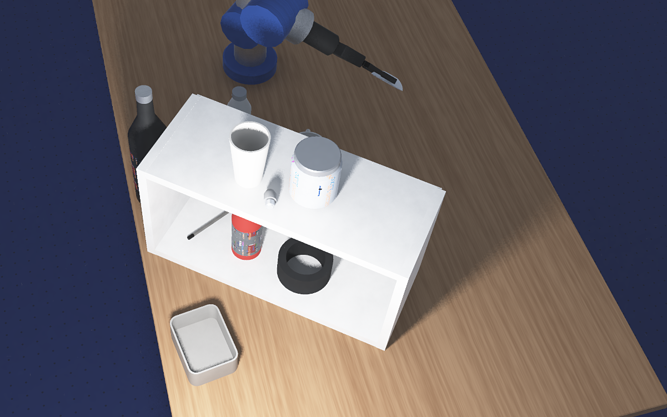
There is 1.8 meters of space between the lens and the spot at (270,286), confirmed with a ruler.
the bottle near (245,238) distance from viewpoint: 1.76 meters
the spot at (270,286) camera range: 1.8 meters
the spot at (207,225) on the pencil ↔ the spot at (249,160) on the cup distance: 0.38 meters
